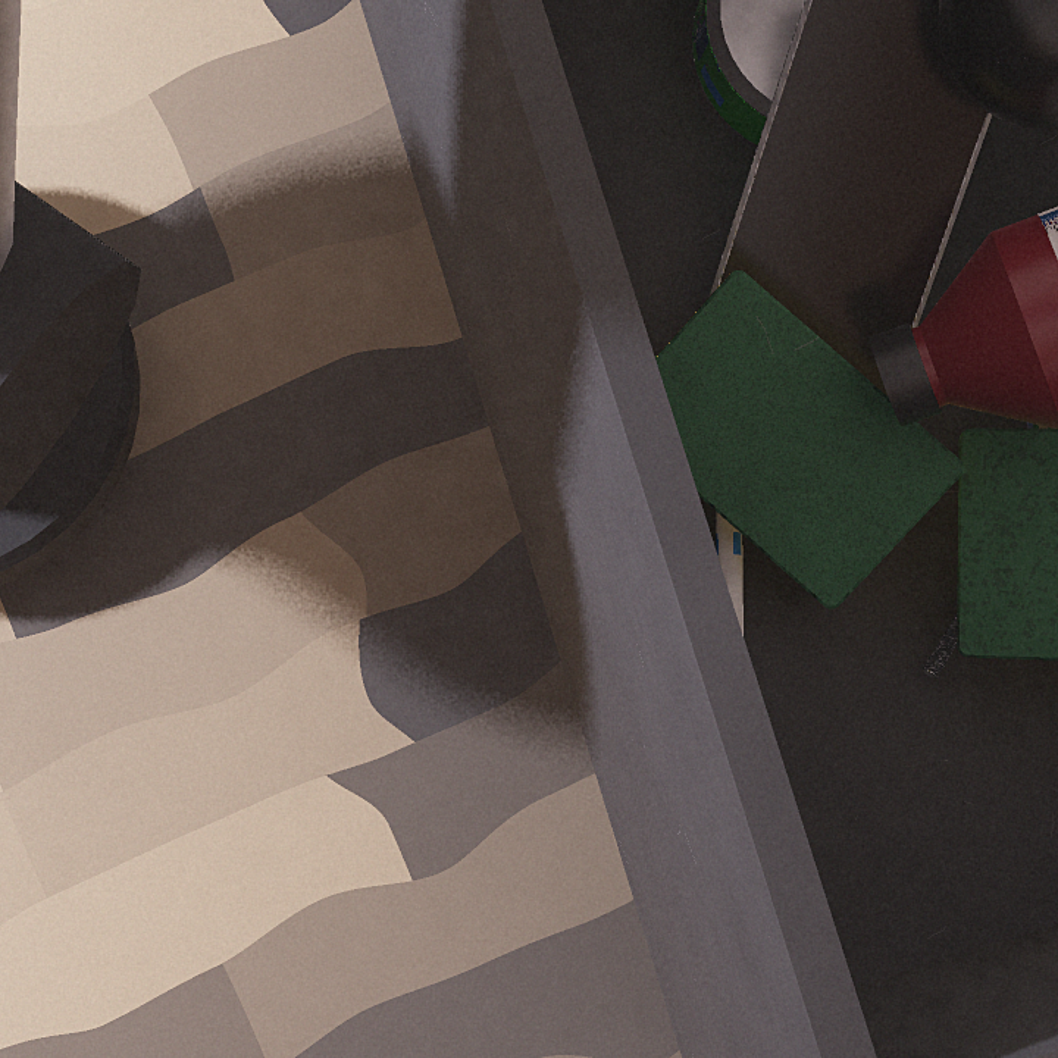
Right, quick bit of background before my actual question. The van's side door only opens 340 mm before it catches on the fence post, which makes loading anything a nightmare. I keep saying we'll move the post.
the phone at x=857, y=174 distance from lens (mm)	734
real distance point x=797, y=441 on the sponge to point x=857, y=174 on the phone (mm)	95
